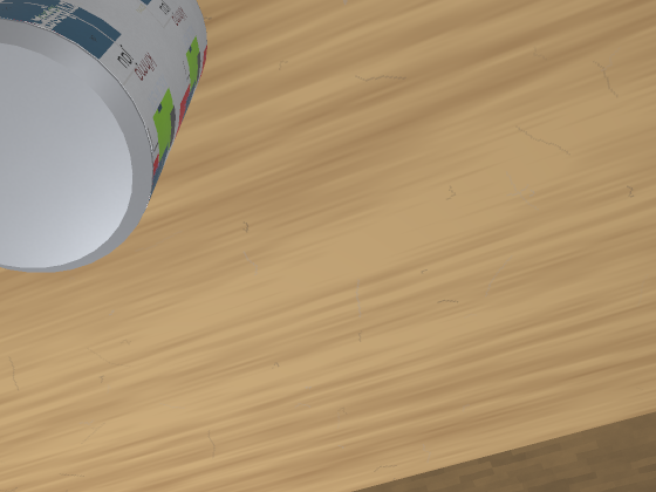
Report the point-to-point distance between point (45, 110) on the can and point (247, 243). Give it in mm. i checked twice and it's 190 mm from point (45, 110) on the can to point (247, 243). 190
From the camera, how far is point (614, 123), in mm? 341
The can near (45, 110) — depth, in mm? 184
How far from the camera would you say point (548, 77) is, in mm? 329
